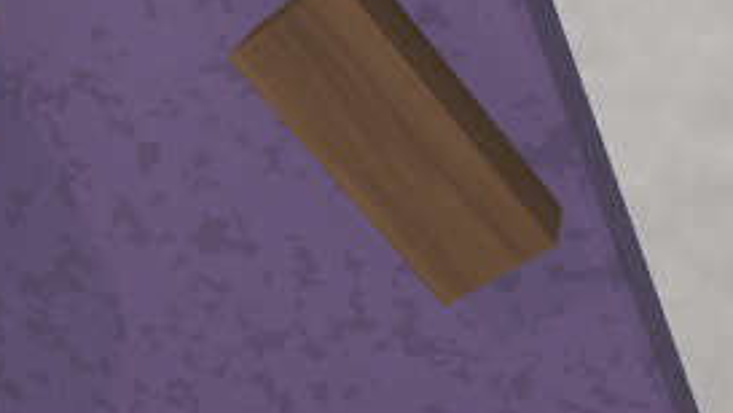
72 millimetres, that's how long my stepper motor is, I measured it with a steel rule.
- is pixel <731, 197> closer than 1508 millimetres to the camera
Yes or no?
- yes
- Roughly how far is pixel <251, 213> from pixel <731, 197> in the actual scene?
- approximately 819 millimetres
